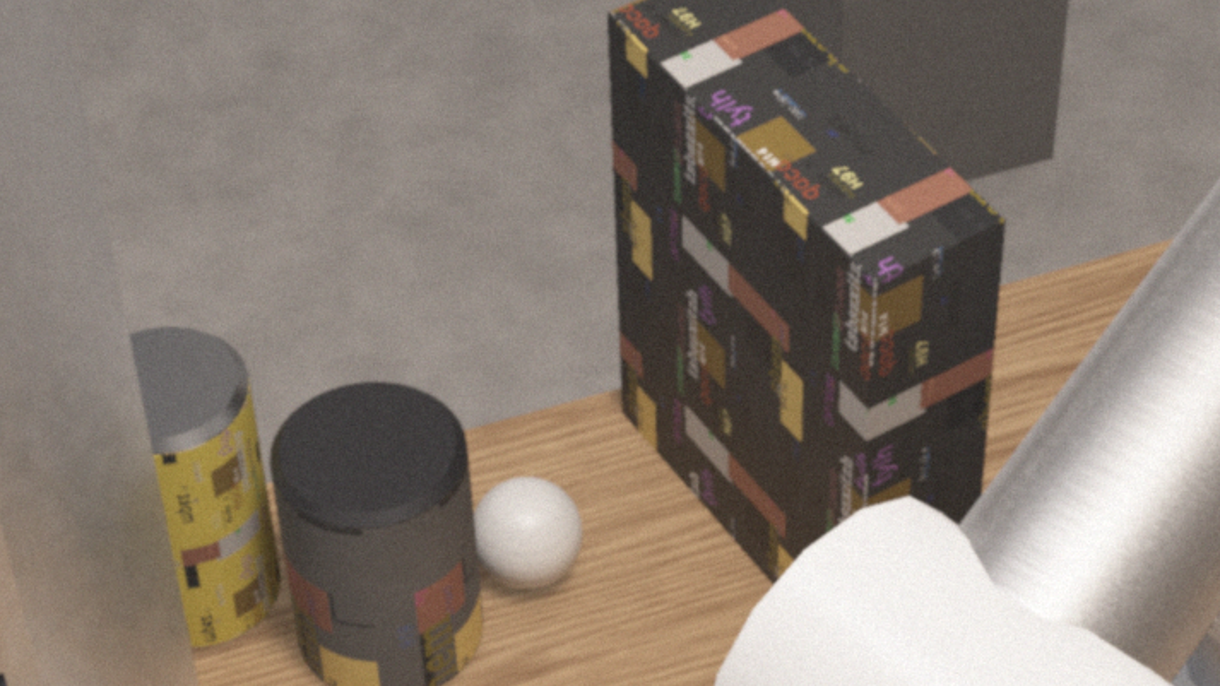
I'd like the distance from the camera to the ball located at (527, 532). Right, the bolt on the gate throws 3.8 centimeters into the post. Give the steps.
True span ≈ 4.1 cm
Opposite edges: (476, 532), (580, 532)
Span in pixels = 580 - 476 = 104 px
Focal length ≈ 3260 px
Depth = focal length · true span / span in pixels = 3260 · 4.1 / 104 = 128.5 cm
